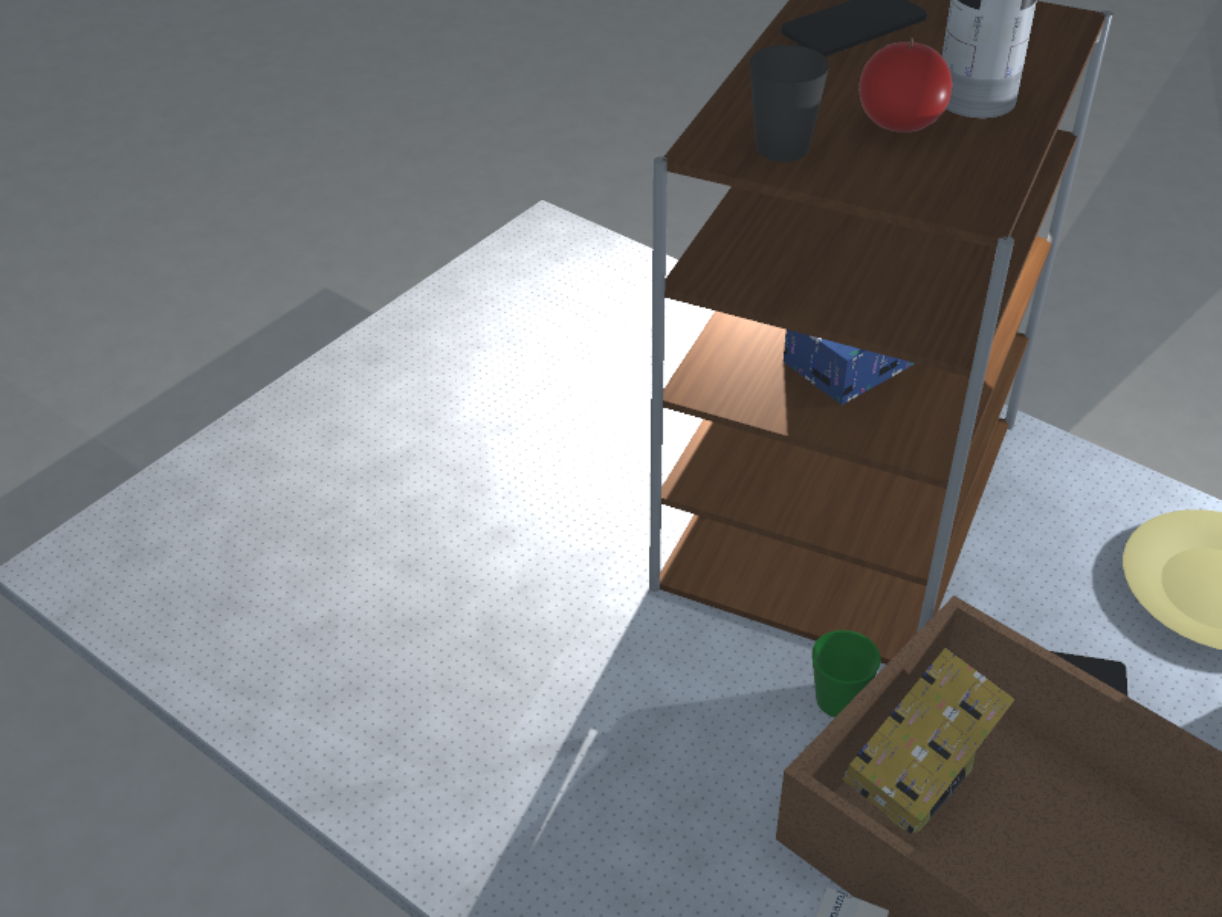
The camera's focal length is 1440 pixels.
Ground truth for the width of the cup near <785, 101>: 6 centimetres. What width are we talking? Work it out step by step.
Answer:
Actual size = 6.0 cm (from the question)
There's nothing to calculate: the width is 6.0 cm.
